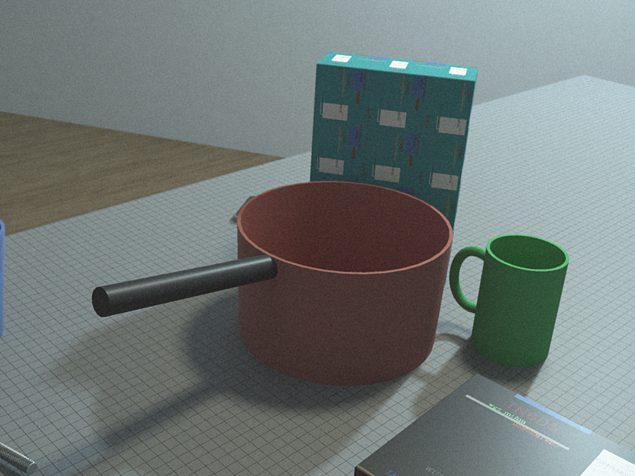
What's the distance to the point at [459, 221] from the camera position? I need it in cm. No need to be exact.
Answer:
104 centimetres
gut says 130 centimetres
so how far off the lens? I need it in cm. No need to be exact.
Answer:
104 centimetres
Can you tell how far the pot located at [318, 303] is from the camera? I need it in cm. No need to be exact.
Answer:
67 centimetres
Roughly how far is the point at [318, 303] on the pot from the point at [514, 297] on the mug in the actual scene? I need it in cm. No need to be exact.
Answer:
18 centimetres
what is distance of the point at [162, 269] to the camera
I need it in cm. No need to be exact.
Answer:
88 centimetres
